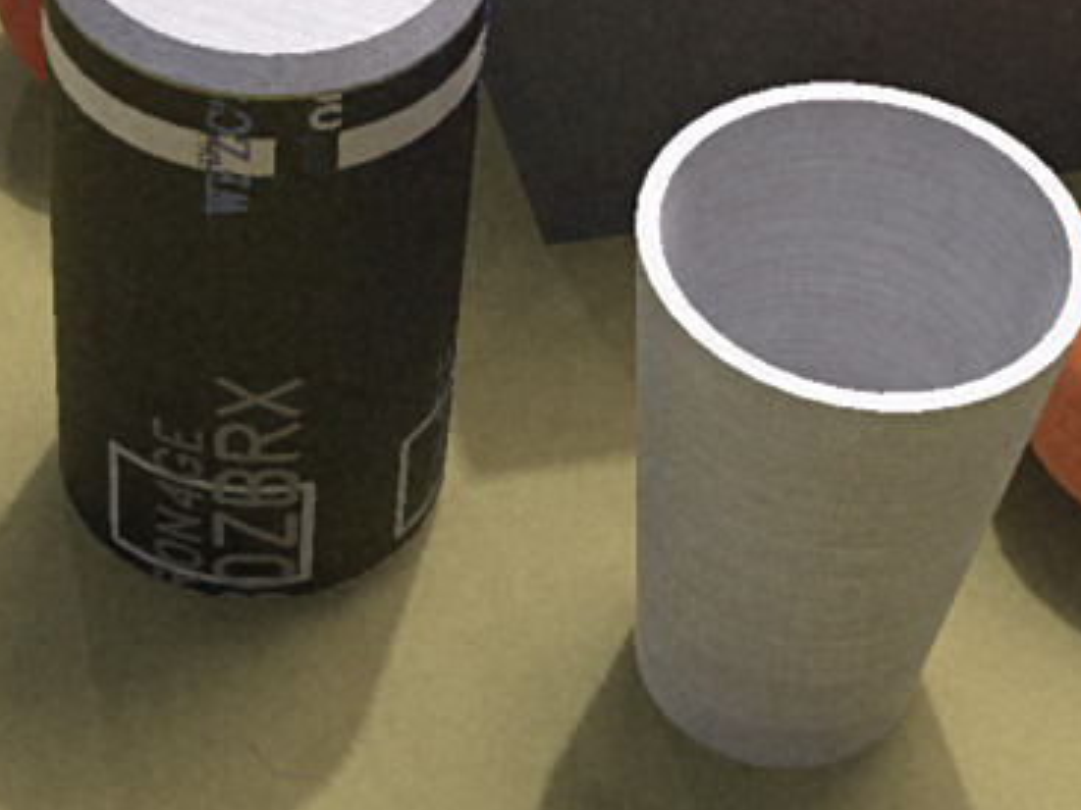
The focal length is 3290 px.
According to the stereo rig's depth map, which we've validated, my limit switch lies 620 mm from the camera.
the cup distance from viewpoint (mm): 463
